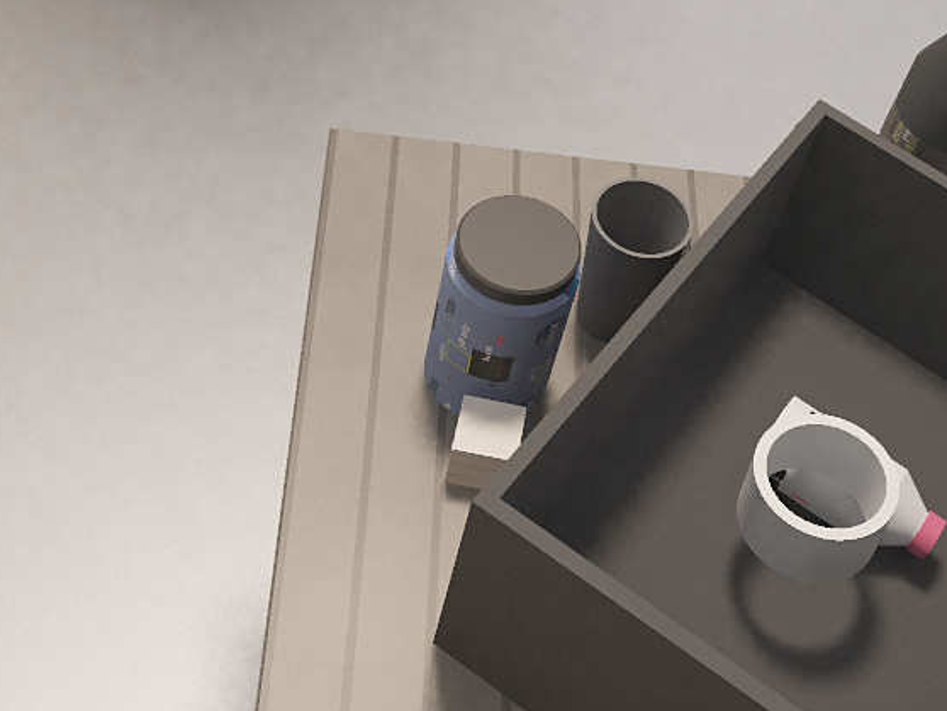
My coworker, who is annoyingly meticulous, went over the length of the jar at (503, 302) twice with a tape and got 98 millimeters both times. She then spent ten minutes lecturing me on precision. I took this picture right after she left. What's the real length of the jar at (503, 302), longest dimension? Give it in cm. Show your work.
Actual size ≈ 9.8 cm, as given
So the length is 9.8 cm.
